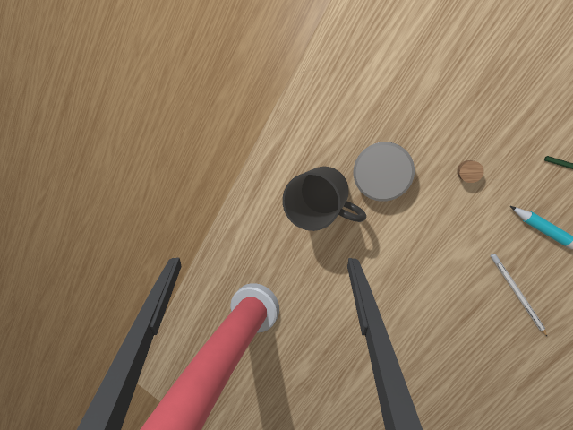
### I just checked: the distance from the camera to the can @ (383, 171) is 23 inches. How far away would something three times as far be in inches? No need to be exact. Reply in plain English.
That comes to 69 inches.

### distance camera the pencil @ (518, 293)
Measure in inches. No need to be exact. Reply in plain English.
The camera is 23 inches from the pencil @ (518, 293).

